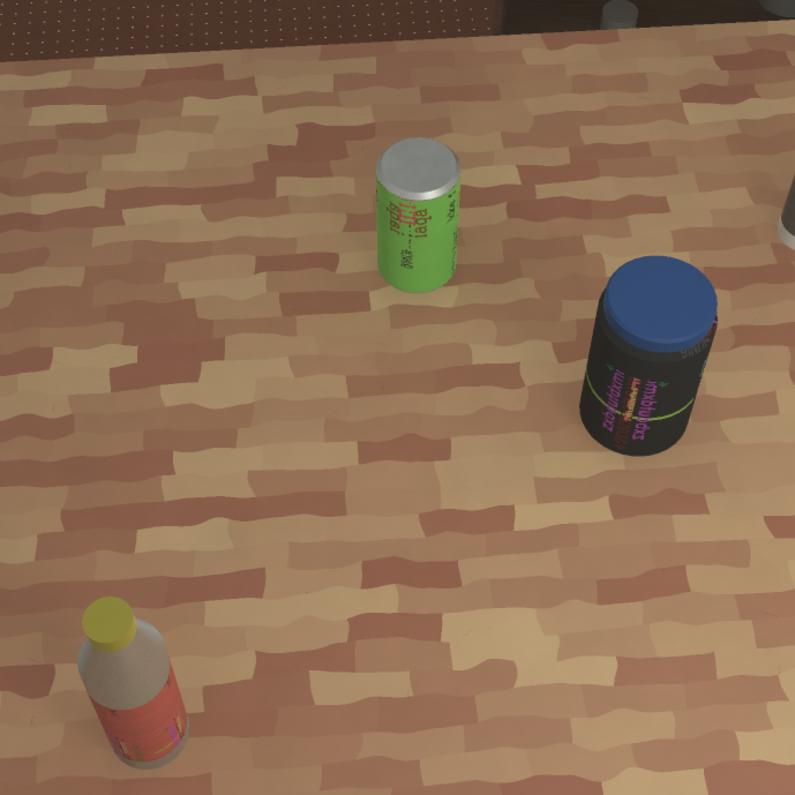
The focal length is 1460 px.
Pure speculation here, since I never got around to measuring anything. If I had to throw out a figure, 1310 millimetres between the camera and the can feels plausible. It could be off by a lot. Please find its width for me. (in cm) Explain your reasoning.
Depth ≈ 114.3 cm
Opposite edges: (377, 215), (458, 215)
Size in pixels = 458 − 377 = 81 px
Real size = depth × size in pixels / focal length = 114.3 × 81 / 1460 = 6.3 cm
